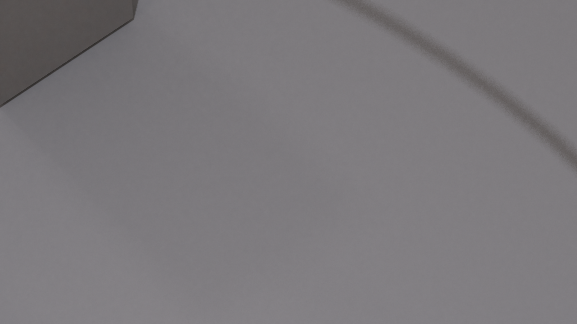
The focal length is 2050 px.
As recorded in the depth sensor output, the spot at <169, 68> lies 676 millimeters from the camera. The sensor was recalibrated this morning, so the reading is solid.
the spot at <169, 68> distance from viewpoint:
676 millimeters.
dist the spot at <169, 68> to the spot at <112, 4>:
28 millimeters.
